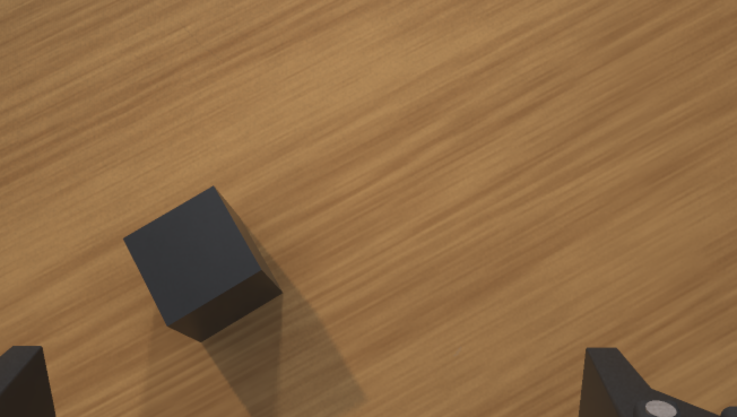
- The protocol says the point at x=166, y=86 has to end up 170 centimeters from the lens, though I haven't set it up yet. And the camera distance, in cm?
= 24
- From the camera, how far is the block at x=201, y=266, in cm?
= 19
